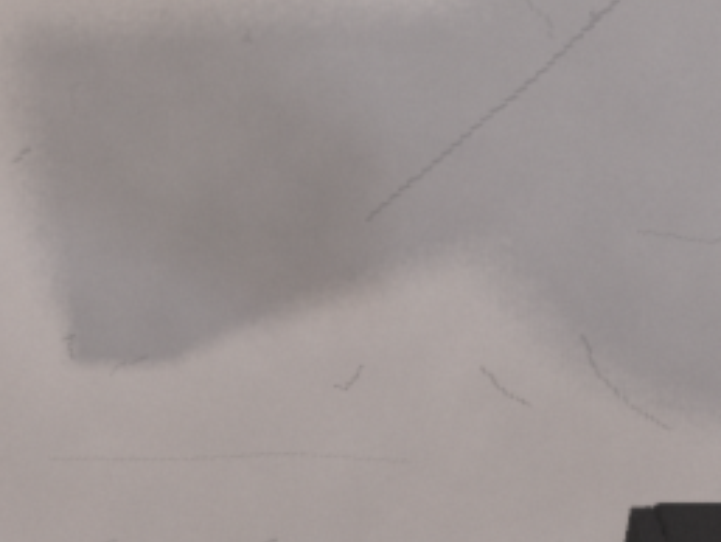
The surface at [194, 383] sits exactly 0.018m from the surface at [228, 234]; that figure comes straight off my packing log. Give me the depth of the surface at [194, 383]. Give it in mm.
134 millimeters
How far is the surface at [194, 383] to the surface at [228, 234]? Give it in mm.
18 millimeters
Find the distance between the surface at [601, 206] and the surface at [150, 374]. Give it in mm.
46 millimeters
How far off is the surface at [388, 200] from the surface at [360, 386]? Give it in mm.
21 millimeters
